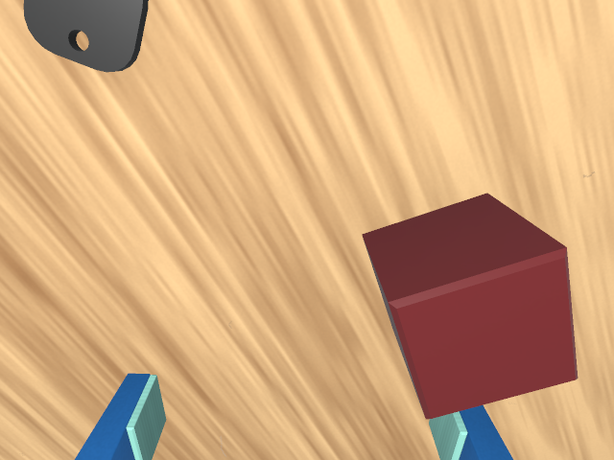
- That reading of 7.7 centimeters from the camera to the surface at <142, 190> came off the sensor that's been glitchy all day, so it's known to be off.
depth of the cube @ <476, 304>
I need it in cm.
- 7.1 centimeters
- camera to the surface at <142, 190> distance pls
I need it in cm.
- 9.4 centimeters
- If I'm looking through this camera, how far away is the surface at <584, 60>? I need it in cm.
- 8.5 centimeters
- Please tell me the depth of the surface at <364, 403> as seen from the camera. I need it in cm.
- 12.6 centimeters
